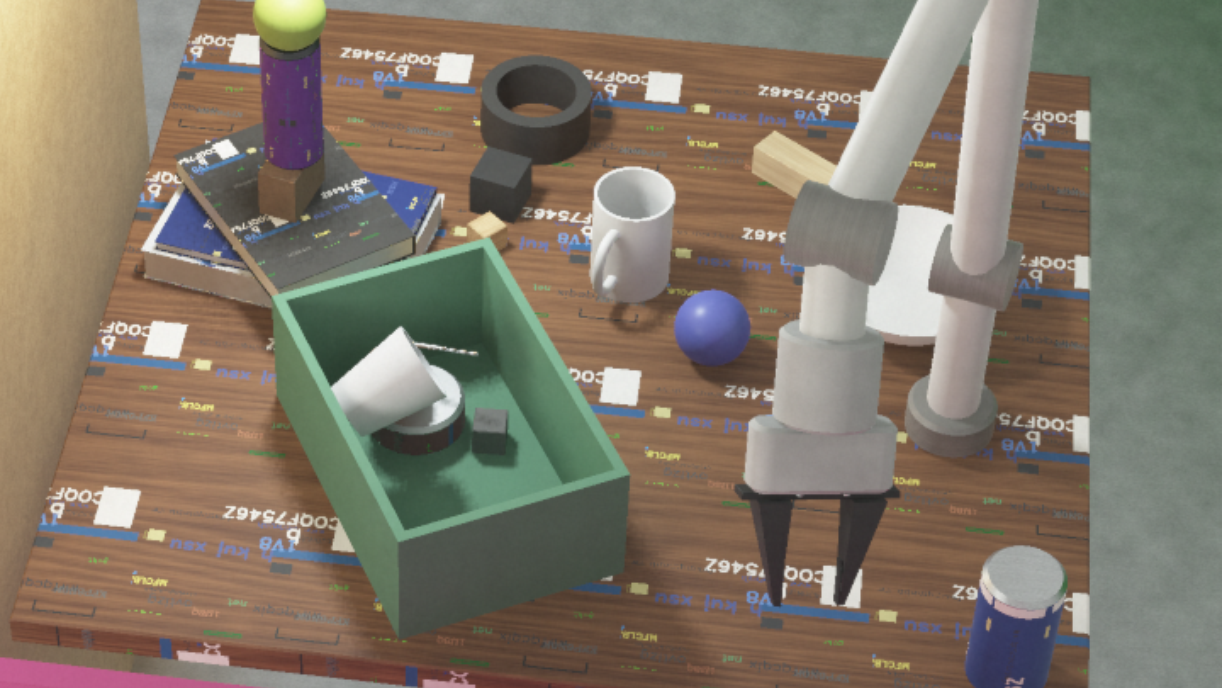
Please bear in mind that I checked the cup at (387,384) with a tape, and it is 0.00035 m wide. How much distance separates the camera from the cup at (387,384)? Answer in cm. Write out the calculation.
0.00035 m can't be right, so I'll go by the picture.
Real size ≈ 8.1 cm
Edges: (344, 414), (425, 361)
Apparent size = √((425 - 344)² + (414 - 361)²) = 97 px
Focal length ≈ 3190 px
Depth = focal length · real size / apparent size = 3190 · 8.1 / 97 = 266.4 cm
